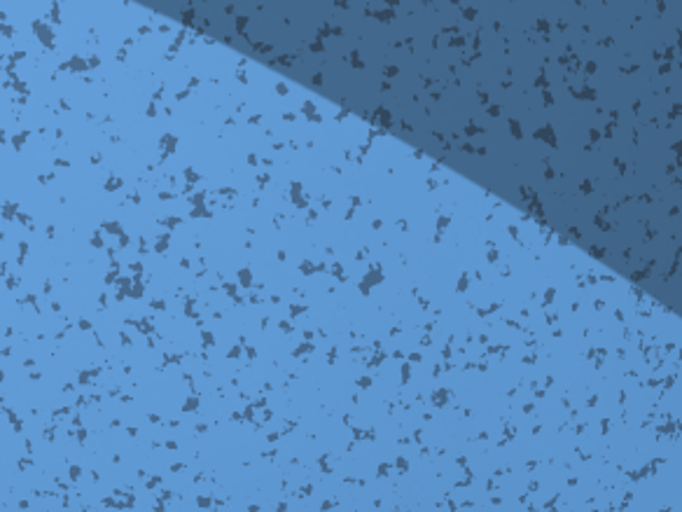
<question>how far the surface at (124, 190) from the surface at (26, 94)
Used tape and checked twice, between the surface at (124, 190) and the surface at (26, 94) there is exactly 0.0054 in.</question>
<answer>It looks closer to 0.7 in, so I'd double-check that 0.0054 in.</answer>
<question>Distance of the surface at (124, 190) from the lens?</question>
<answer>Roughly 4.4 in.</answer>
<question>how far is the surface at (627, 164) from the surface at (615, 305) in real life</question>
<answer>Roughly 0.8 in.</answer>
